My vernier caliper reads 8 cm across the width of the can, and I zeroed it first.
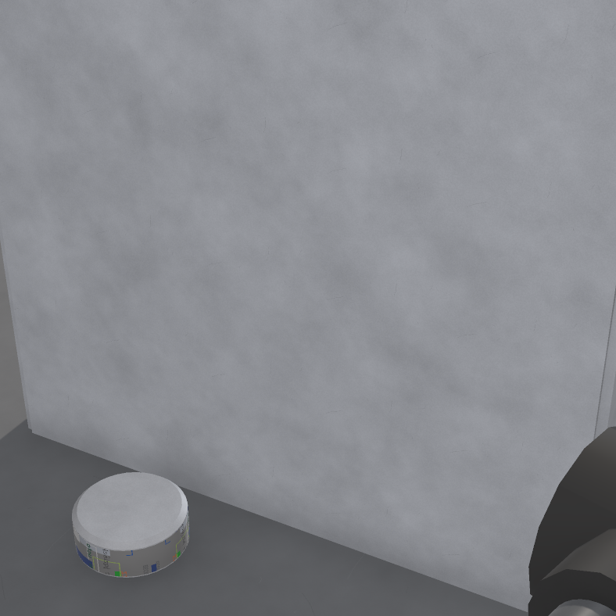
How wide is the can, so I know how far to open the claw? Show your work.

Physical span = 8.0 cm (your figure)
There's nothing to calculate: the width is 8.0 cm.
